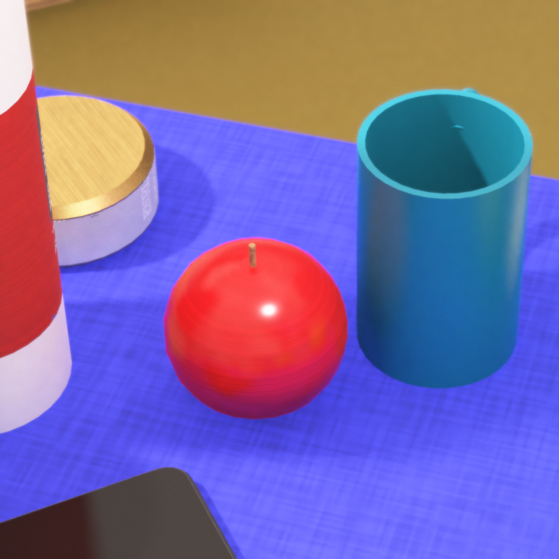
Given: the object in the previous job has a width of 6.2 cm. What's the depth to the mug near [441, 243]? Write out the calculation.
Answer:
True size ≈ 6.5 cm
Endpoints: (357, 237), (525, 238)
Size in the image = sqrt((525 - 357)^2 + (238 - 237)^2) = 168 px
Focal length ≈ 1980 px
Distance from the camera = focal length * true size / size in the image = 1980 * 6.5 / 168 = 76.6 cm
